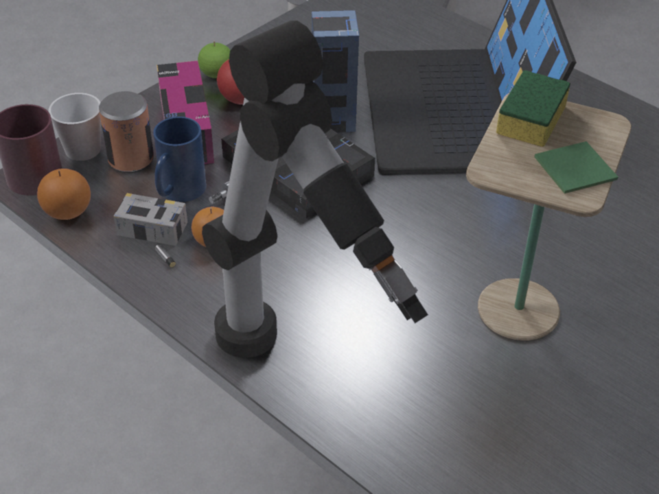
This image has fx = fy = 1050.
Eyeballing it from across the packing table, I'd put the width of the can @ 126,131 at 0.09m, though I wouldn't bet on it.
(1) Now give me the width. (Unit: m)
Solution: 0.07 meters
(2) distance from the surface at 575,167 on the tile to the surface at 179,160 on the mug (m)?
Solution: 0.61 meters
